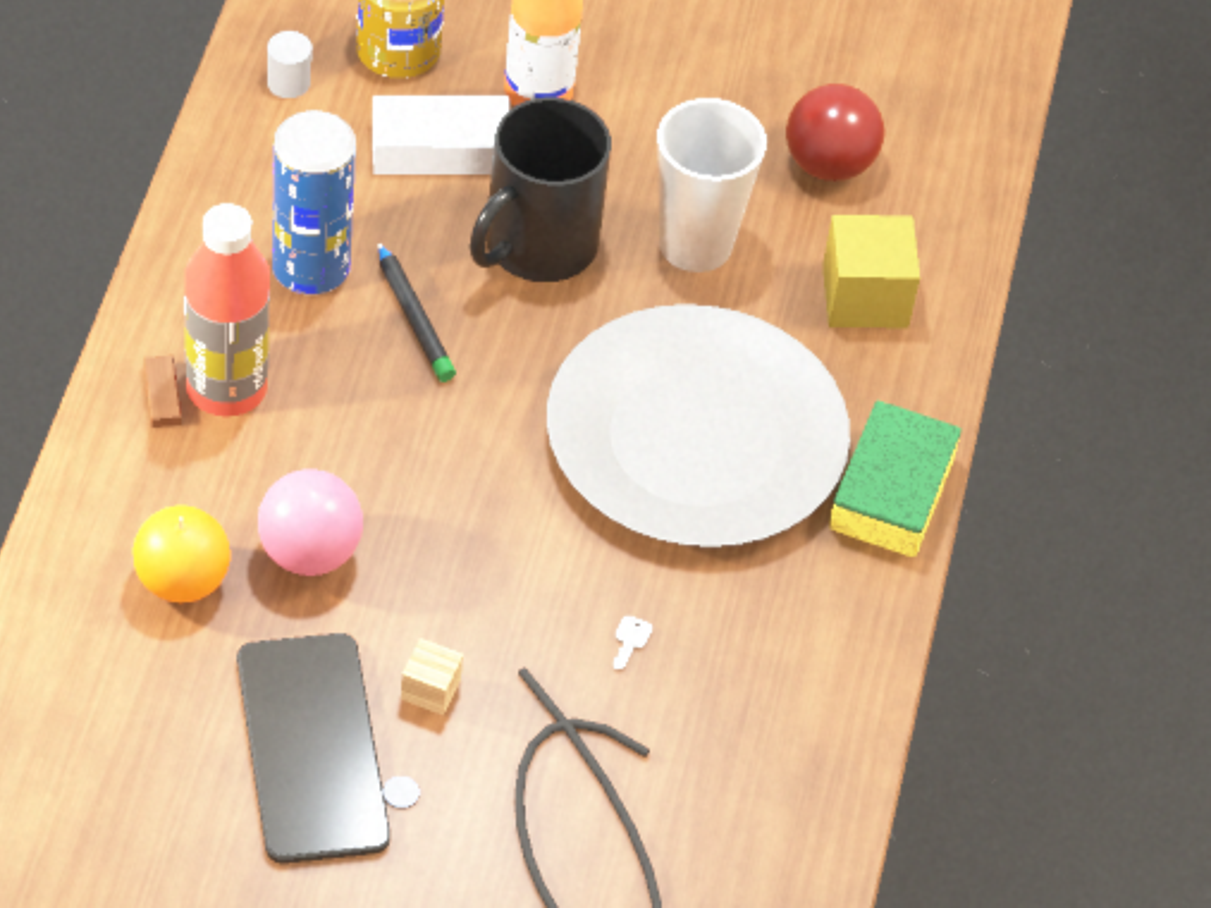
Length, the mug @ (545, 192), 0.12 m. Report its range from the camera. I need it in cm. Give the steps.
Real size = 12.0 cm (as stated)
Opposite edges: (527, 277), (567, 100)
Apparent size = sqrt((567 - 527)^2 + (277 - 100)^2) = 181 px
Focal length: about 3770 px
Distance = focal length * real size / apparent size = 3770 * 12.0 / 181 = 249.9 cm
